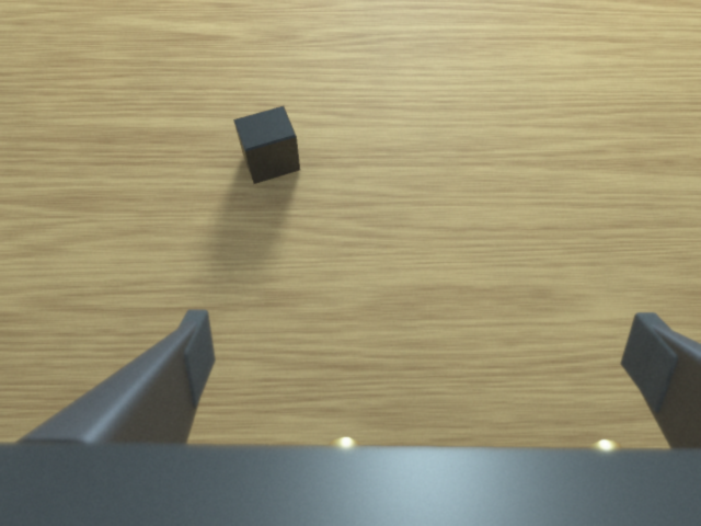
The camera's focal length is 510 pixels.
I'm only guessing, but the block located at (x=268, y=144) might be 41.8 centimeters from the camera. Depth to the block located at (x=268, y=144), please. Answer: 32.2 centimeters
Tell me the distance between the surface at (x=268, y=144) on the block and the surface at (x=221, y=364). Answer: 13.9 centimeters
